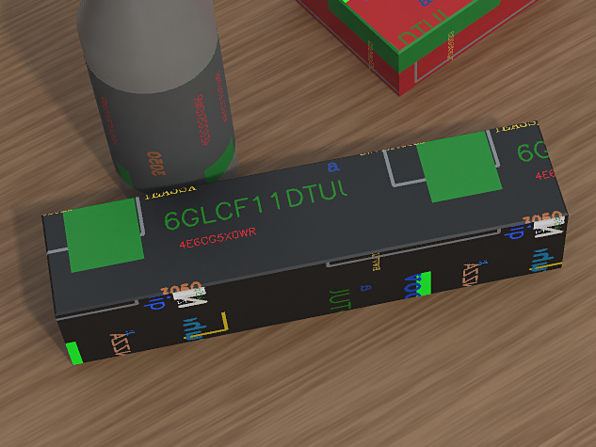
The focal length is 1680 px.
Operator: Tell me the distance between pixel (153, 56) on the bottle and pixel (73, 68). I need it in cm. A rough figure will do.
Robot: ~14 centimeters
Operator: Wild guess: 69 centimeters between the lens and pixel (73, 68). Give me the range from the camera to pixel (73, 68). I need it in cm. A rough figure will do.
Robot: ~72 centimeters
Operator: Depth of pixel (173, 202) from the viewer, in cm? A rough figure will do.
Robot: ~64 centimeters
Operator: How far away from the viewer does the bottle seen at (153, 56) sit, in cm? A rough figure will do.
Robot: ~60 centimeters
